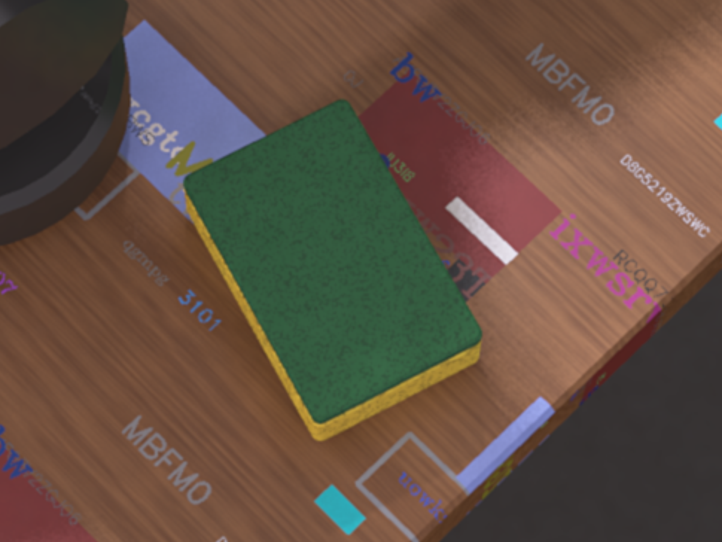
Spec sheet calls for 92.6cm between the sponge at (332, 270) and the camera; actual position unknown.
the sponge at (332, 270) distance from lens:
94.2cm.
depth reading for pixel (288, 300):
93.9cm.
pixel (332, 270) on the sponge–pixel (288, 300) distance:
1.7cm.
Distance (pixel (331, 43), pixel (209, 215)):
8.3cm.
